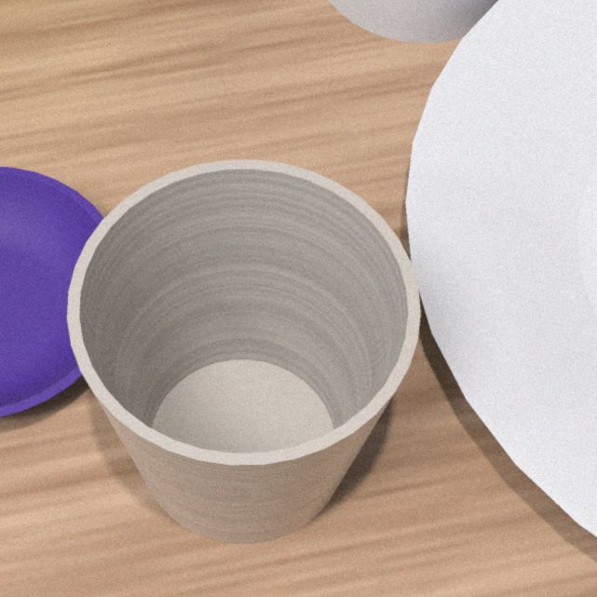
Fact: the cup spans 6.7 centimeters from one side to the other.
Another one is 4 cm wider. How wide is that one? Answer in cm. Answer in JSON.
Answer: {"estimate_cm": 10.7}
